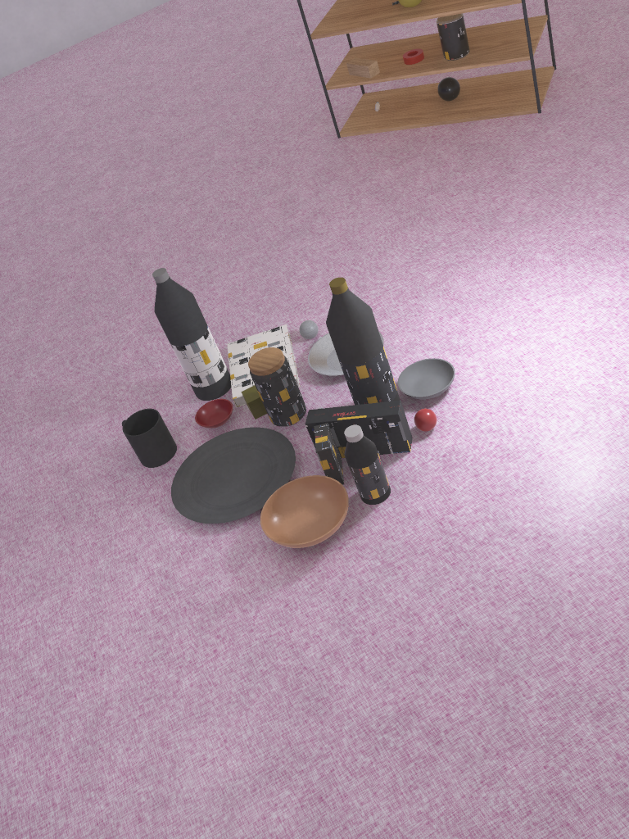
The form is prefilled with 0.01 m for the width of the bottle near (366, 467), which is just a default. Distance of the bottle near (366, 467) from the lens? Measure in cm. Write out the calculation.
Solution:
Real size ≈ 5.4 cm
Edge pixels: (350, 470), (380, 459)
Apparent size = sqrt((380 - 350)^2 + (470 - 459)^2) = 32 px
Focal length ≈ 940 px
Depth = focal length * real size / apparent size = 940 * 5.4 / 32 = 158.6 cm
